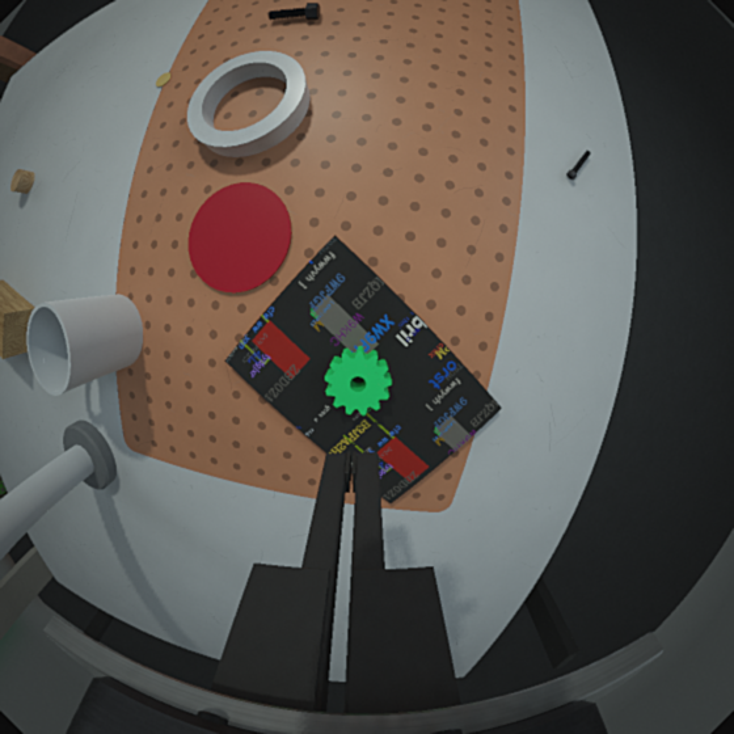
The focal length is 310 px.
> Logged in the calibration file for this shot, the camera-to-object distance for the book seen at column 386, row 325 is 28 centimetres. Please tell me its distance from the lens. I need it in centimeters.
28 centimetres, going by the figure you gave.
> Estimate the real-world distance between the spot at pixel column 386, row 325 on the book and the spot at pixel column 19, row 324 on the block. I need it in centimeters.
I get 53.9 centimetres.
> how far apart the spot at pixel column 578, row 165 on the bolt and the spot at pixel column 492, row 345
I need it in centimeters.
I get 23.5 centimetres.
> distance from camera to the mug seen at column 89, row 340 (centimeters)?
20.9 centimetres from the camera.
